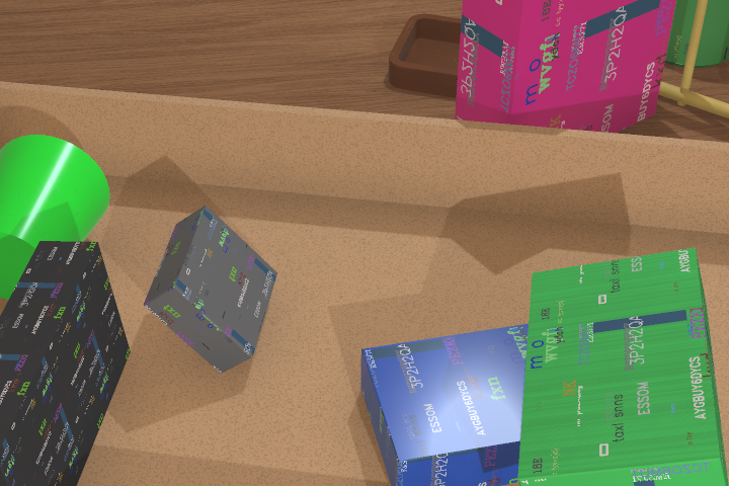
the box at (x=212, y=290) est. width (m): 0.08
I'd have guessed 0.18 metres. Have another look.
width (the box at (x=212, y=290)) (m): 0.08
